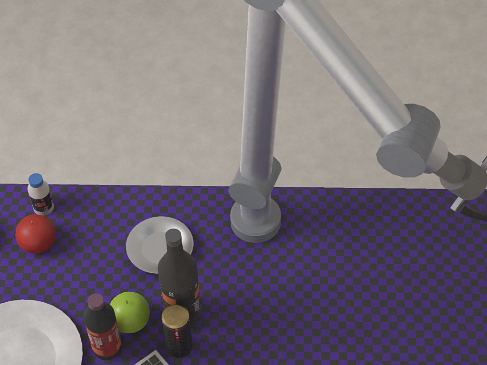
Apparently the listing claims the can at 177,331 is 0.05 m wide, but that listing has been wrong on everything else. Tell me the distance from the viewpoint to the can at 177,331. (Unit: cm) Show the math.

Physical size ≈ 5.1 cm
Edge pixels: (164, 332), (190, 329)
Size in pixels = √((190 − 164)² + (332 − 329)²) = 26 px
Focal length ≈ 1100 px
Depth = focal length × physical size / size in pixels = 1100 × 5.1 / 26 = 215.8 cm
